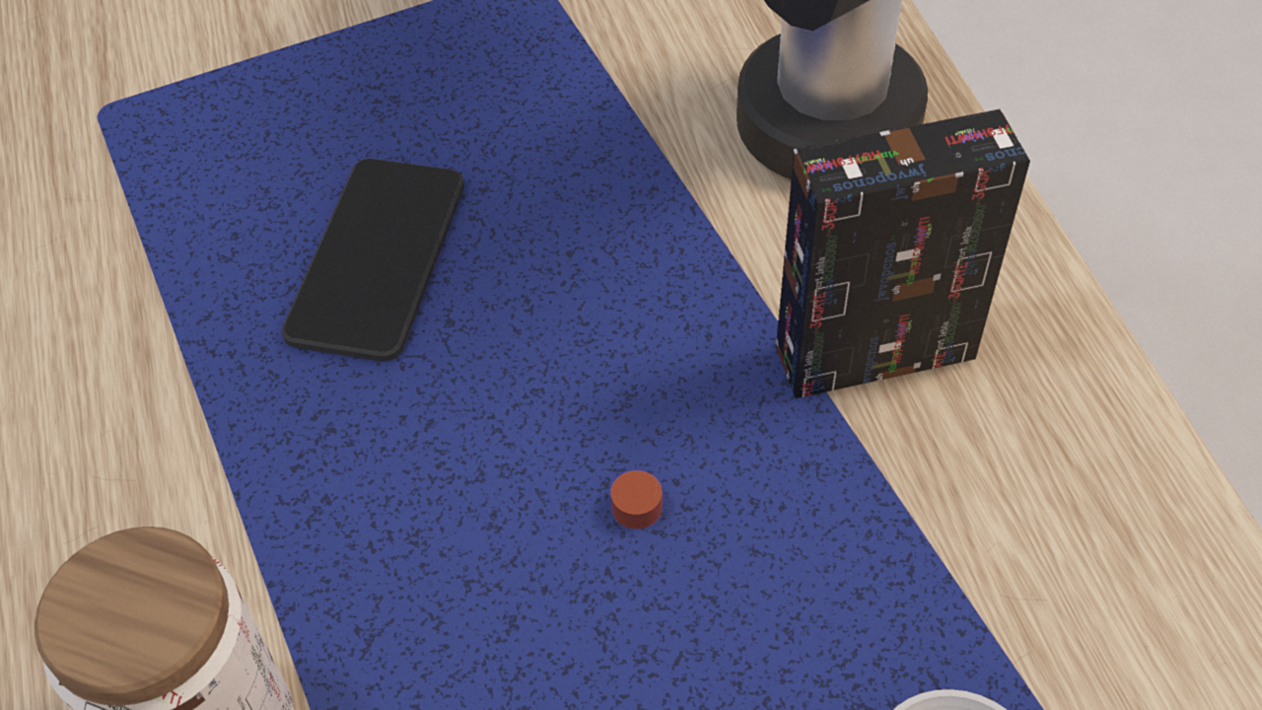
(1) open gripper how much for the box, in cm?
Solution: 11 cm
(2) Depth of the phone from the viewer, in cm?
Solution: 84 cm
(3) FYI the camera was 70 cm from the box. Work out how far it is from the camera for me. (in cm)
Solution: 70 cm
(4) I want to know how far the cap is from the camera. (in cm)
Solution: 73 cm
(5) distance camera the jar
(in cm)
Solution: 57 cm
